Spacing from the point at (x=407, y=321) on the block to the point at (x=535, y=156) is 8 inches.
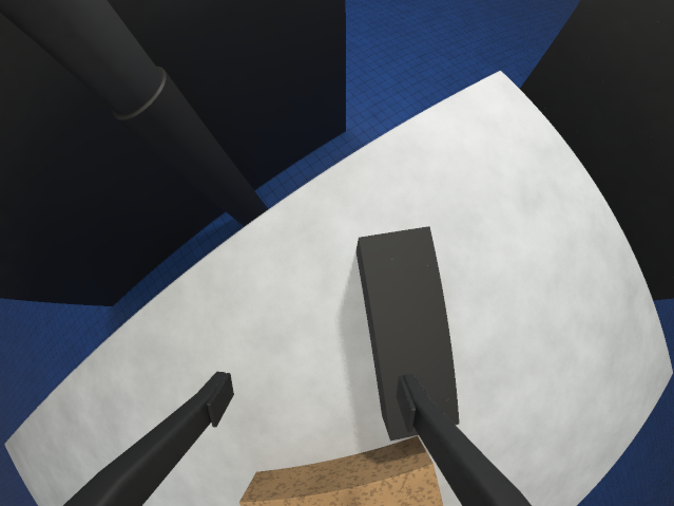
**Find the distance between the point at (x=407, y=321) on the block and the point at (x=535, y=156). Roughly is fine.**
Straight line: 8 inches.

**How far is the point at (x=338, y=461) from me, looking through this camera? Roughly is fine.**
The camera is 7 inches from the point at (x=338, y=461).

